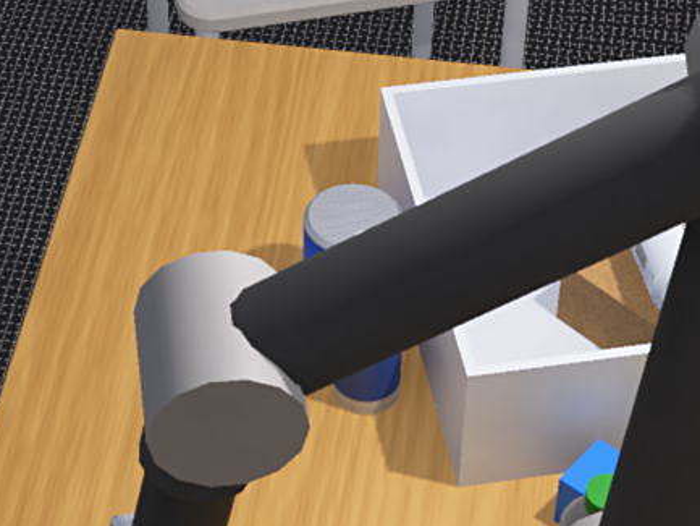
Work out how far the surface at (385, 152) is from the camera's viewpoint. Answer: 178 centimetres.
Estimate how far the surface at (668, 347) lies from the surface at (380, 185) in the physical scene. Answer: approx 63 centimetres
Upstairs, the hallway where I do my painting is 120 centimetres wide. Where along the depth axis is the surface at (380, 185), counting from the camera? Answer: Maybe 182 centimetres.
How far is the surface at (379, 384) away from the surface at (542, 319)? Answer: My estimate is 16 centimetres.
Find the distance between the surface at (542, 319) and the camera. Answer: About 176 centimetres.
